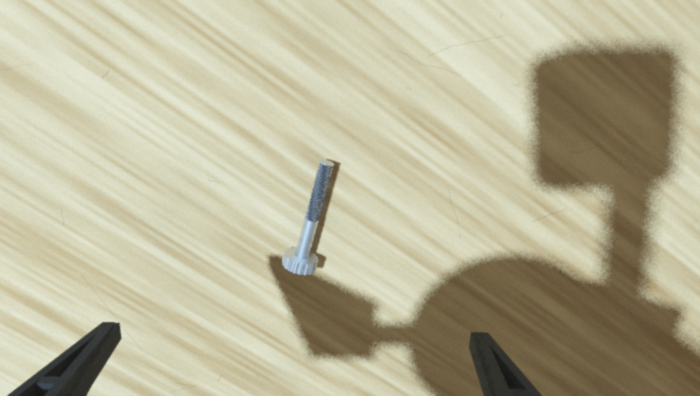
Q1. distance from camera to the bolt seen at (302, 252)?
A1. 20.4 cm

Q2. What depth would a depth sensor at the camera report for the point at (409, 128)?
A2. 19.8 cm

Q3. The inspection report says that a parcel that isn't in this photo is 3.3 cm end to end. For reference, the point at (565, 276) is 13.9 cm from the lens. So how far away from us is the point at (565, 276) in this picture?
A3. 13.9 cm

